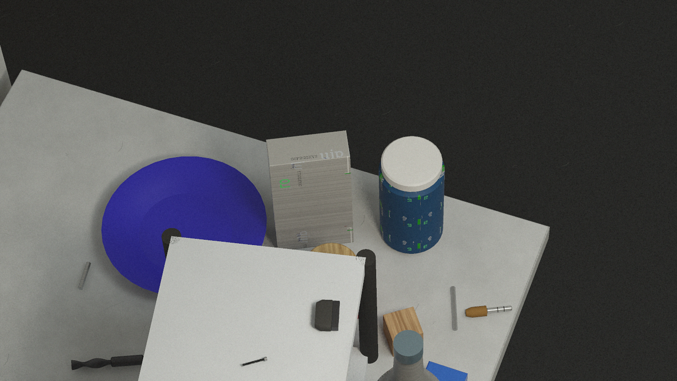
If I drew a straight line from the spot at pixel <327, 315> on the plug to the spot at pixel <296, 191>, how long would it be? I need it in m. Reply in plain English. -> Roughly 0.25 m in a straight line.
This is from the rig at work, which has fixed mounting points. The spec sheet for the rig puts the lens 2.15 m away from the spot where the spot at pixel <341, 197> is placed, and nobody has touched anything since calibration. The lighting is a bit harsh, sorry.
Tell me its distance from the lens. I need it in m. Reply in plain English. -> From what you told me, 2.15 m.
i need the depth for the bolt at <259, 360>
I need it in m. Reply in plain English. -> 1.91 m from the camera.
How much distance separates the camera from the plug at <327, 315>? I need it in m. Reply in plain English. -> 1.93 m from the camera.
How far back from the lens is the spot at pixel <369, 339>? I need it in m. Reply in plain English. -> That's 2.1 m.
